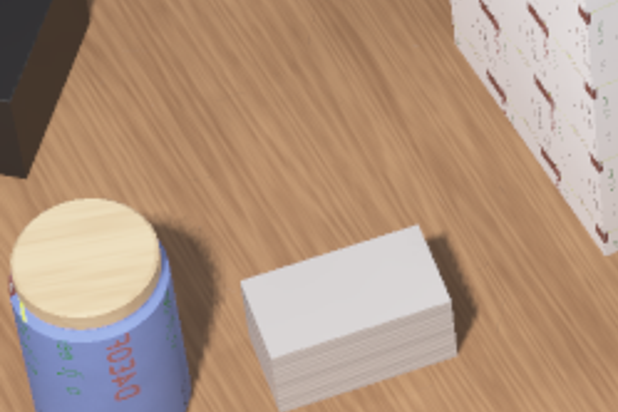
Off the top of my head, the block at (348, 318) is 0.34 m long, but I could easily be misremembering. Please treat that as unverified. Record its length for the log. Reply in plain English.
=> Around 0.11 m, longest side.
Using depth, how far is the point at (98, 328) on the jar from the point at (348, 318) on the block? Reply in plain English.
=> About 0.15 m apart.
